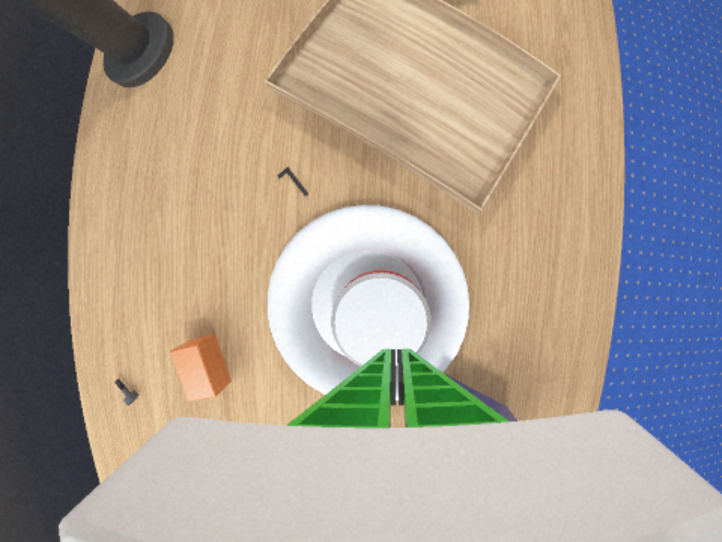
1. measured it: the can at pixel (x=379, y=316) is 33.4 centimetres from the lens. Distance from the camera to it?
33.4 centimetres
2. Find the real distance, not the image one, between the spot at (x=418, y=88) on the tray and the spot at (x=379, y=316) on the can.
22 centimetres
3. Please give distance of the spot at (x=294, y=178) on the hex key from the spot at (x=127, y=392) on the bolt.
30.7 centimetres
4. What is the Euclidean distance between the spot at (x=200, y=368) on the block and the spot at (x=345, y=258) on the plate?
17.3 centimetres
